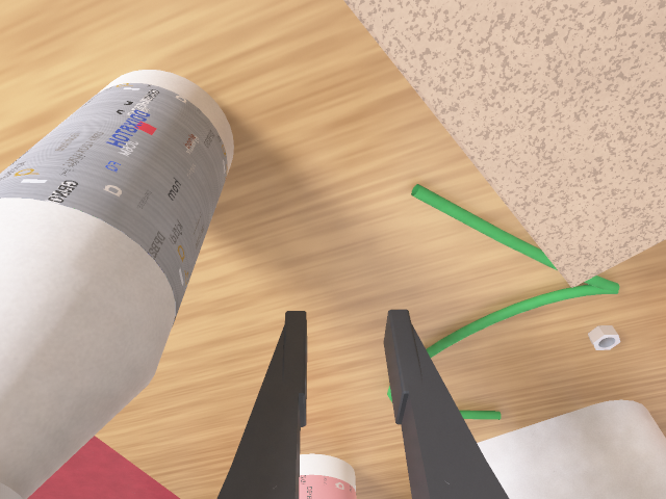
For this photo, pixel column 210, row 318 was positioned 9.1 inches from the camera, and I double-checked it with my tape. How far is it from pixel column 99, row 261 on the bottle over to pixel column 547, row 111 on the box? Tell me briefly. 3.8 inches
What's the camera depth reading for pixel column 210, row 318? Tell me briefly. The answer is 9.1 inches.
